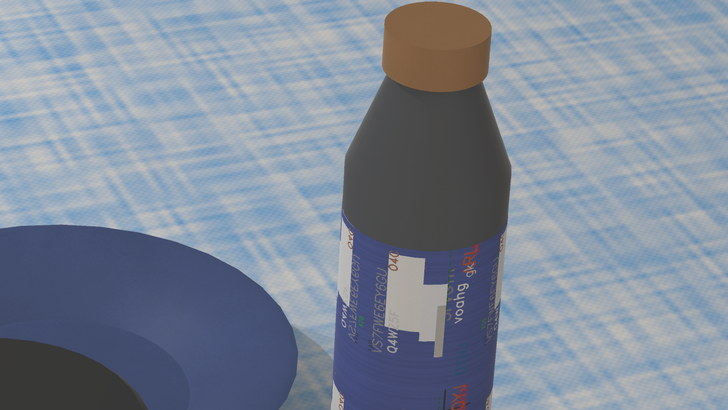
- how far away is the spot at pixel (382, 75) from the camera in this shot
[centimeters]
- 106.7 cm
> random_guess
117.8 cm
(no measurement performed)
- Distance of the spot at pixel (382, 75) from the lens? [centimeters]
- 106.7 cm
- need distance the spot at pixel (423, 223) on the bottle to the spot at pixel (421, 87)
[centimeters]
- 3.9 cm
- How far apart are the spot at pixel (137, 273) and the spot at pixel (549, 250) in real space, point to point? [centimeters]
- 14.7 cm
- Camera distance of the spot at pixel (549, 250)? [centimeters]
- 96.2 cm
